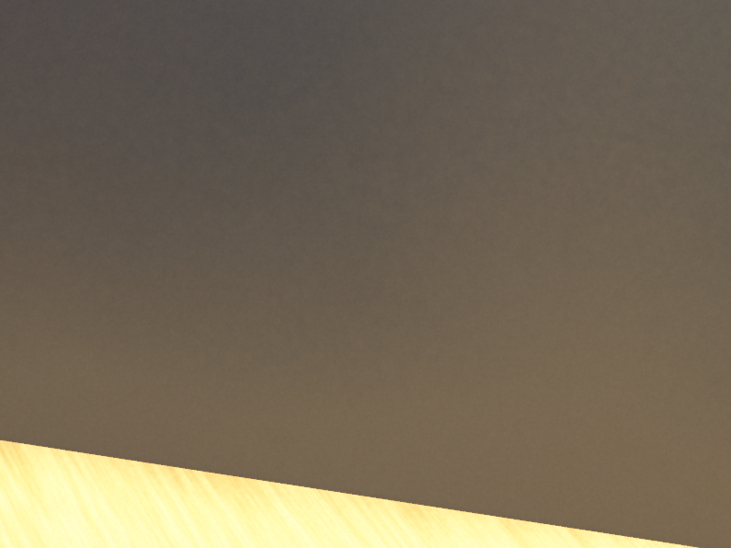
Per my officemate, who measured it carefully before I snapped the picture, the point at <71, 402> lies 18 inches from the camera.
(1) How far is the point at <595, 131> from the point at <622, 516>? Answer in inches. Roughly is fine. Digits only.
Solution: 6
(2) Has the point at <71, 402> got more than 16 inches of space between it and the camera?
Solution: Yes
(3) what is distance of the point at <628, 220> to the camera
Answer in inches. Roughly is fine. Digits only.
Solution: 14
